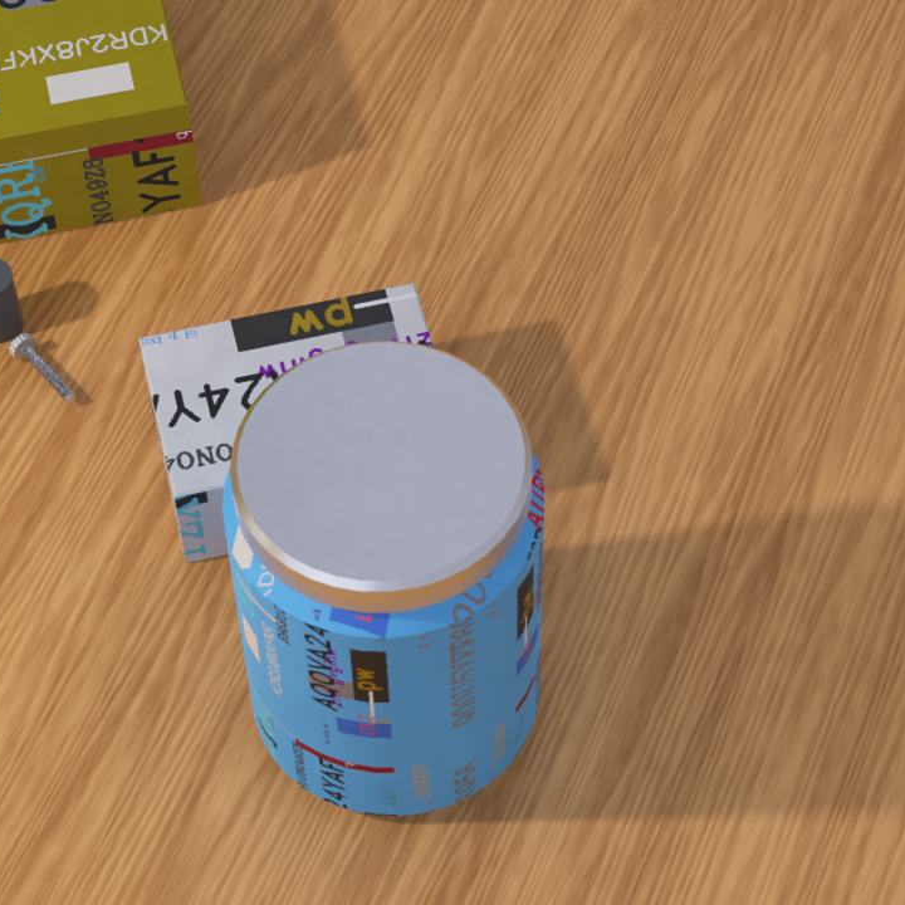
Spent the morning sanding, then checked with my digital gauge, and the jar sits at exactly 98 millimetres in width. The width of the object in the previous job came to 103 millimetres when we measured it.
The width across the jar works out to 98 millimetres.
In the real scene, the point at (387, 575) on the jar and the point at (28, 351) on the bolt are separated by 278 millimetres, point to point.
